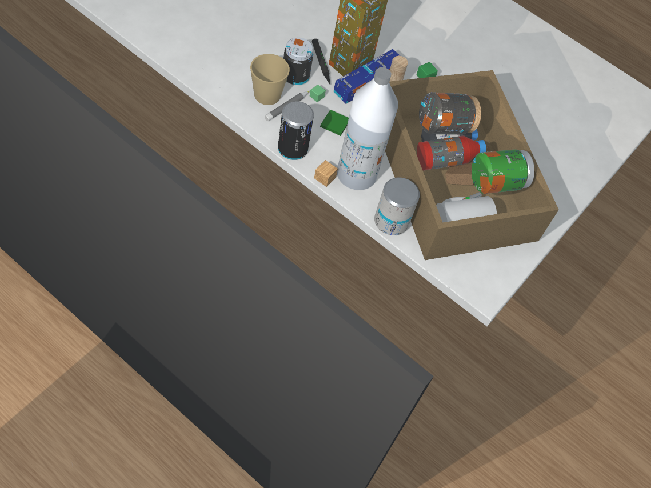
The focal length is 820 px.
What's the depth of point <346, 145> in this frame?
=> 1.67 meters
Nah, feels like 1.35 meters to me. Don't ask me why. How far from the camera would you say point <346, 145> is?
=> 1.67 meters
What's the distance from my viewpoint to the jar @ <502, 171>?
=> 1.65 meters
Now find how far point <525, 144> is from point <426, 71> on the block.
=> 0.33 meters
